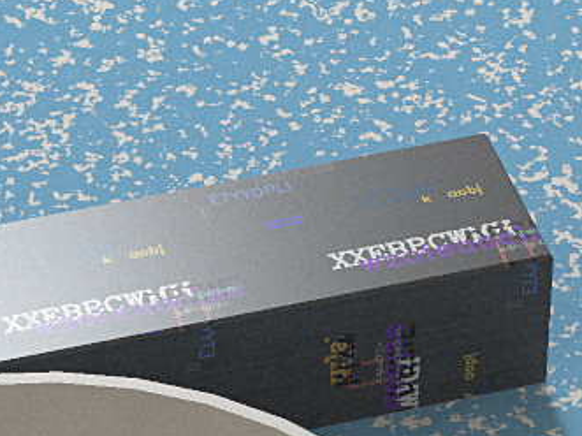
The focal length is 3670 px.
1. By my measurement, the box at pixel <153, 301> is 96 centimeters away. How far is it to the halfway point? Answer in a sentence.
That would be 48 centimeters.
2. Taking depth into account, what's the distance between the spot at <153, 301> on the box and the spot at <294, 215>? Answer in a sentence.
I get 5.1 centimeters.
